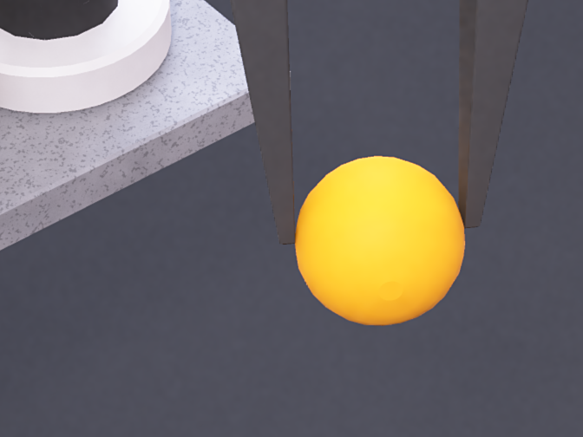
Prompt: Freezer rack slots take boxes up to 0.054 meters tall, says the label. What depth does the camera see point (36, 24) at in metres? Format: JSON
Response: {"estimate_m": 1.067}

